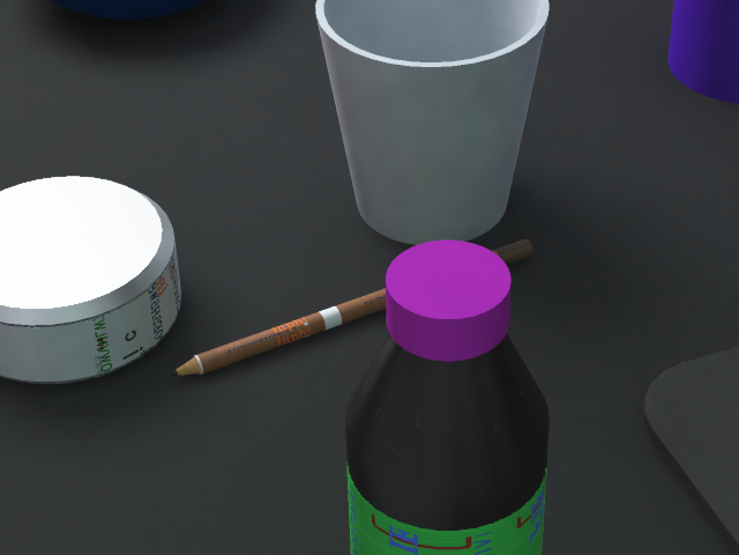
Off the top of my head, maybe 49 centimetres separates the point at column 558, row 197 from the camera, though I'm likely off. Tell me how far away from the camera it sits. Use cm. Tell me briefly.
Approximately 67.4 centimetres.
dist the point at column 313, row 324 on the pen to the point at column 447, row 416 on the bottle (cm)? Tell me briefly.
Looks like 20.7 centimetres.
